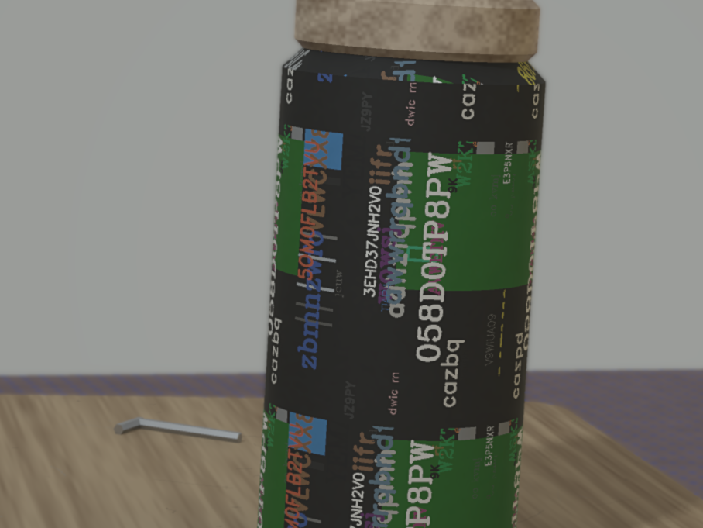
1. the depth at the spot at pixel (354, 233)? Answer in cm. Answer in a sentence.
I'd say 57.8 centimetres.
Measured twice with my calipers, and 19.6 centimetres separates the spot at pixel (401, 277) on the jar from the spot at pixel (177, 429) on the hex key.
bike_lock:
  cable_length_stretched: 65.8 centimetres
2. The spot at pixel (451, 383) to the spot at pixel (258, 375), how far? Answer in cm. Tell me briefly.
466.4 centimetres
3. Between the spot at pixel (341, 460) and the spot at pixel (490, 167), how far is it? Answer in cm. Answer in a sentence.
It comes to 7.9 centimetres.
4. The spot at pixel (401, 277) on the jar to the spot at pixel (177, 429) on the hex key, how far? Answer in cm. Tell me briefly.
According to the information above, 19.6 centimetres.
